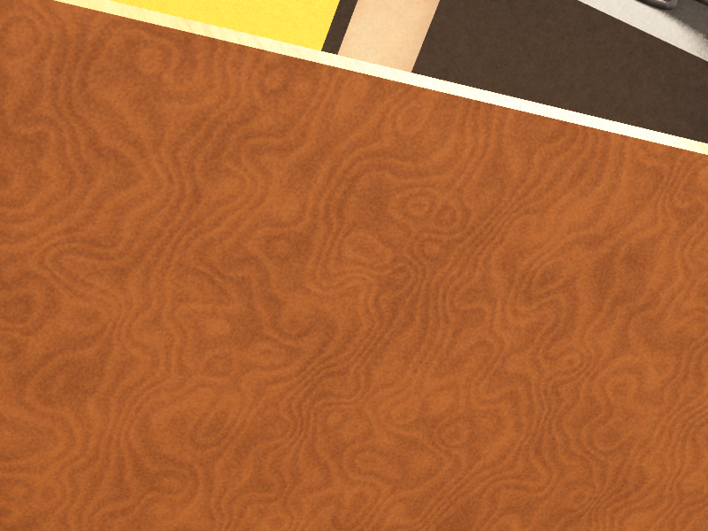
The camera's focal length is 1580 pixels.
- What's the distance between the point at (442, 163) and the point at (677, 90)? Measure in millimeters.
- 202 millimeters
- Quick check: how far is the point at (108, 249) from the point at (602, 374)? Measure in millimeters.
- 347 millimeters
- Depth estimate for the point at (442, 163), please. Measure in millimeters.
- 915 millimeters
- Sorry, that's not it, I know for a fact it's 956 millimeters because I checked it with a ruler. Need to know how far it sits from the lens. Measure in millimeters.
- 956 millimeters
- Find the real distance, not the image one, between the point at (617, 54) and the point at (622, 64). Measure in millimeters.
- 8 millimeters
